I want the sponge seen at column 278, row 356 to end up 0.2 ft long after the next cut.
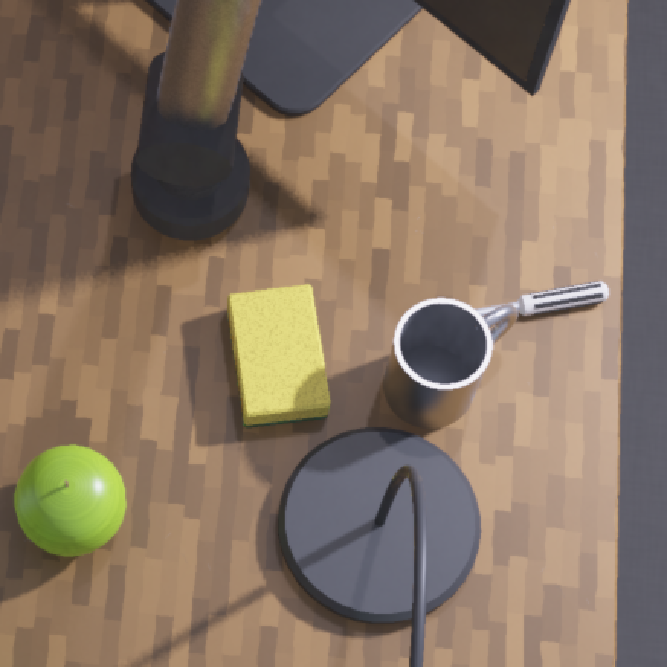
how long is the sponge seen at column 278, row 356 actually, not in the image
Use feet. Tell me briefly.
It comes to about 0.3 ft.

